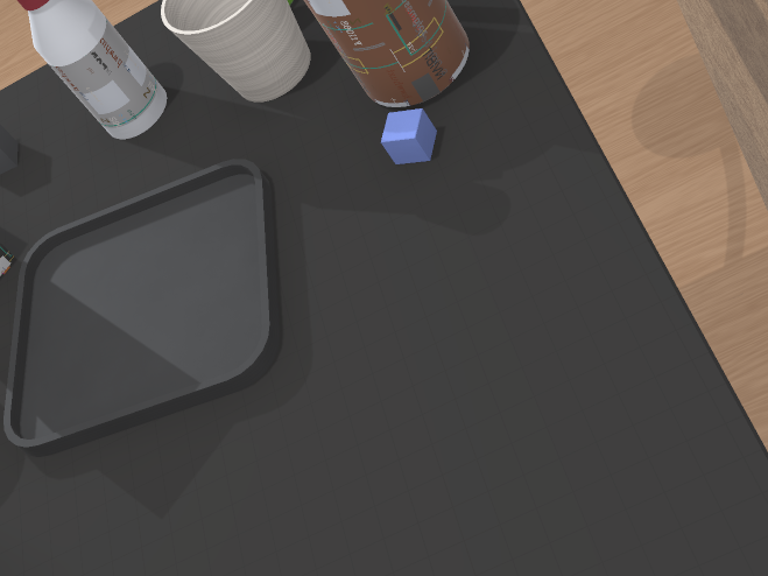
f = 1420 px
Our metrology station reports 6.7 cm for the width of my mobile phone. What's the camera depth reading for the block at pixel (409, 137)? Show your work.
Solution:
True size ≈ 3.8 cm
Edge pixels: (381, 139), (435, 133)
Size in pixels = √((435 − 381)² + (139 − 133)²) = 54 px
Distance from the camera = focal length × true size / size in pixels = 1420 × 3.8 / 54 = 99.9 cm
